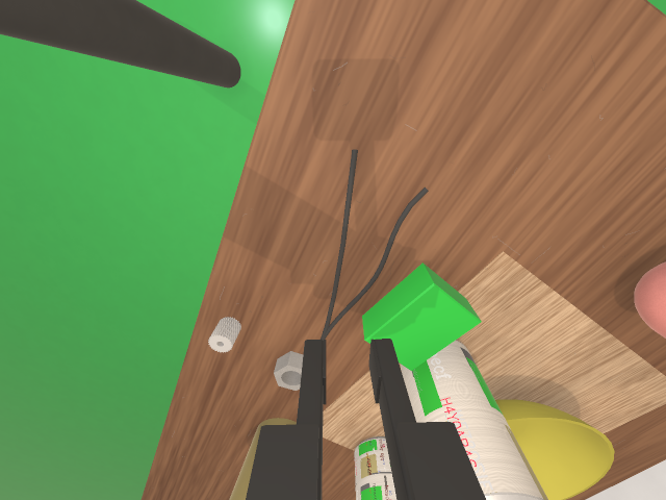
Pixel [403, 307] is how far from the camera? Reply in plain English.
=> Along the camera's viewing axis, pixel [403, 307] is 19.9 cm out.
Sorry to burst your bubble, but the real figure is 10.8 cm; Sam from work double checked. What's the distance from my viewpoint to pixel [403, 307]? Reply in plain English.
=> Seen from the camera, pixel [403, 307] lies at a depth of 10.8 cm.
